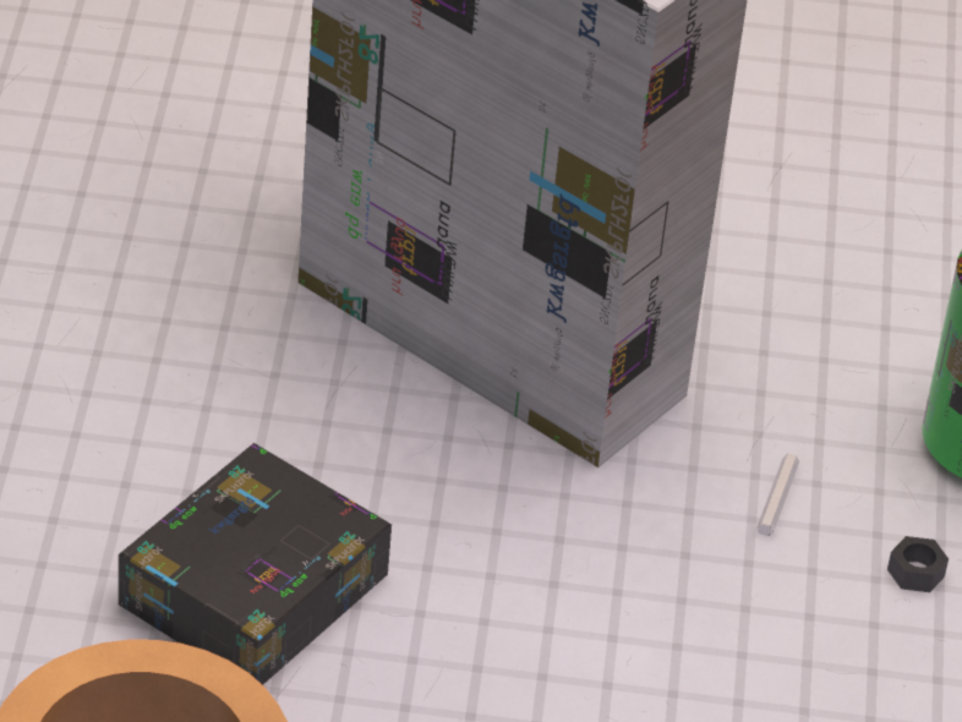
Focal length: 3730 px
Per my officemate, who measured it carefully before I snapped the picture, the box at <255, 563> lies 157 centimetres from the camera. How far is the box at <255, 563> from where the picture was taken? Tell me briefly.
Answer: 157 centimetres from the camera.
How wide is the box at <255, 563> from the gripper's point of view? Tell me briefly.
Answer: 10 centimetres
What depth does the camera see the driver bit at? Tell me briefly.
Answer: The depth is 164 centimetres.
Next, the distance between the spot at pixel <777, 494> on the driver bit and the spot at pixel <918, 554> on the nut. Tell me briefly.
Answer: It comes to 7 centimetres.
